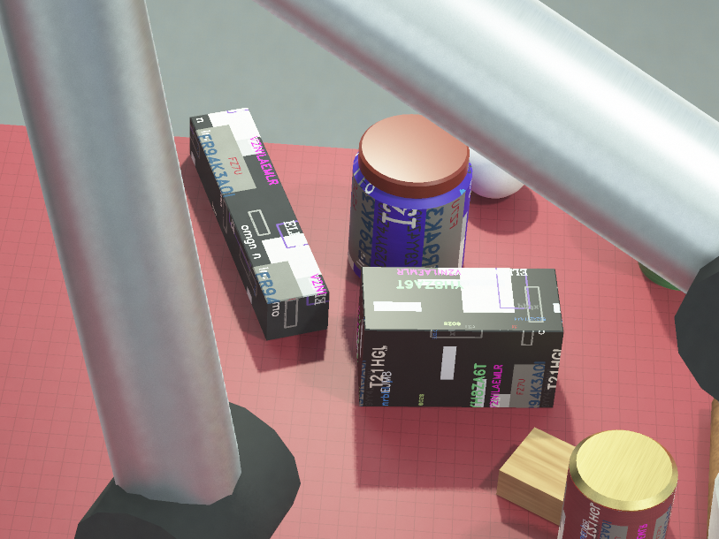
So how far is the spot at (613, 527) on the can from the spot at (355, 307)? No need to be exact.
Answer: 34 centimeters
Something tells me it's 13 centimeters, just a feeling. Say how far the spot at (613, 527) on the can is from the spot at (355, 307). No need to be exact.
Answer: 34 centimeters
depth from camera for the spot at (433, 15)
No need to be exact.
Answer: 109 centimeters
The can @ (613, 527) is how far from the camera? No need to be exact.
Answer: 150 centimeters
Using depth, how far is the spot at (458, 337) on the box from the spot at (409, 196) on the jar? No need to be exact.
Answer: 12 centimeters
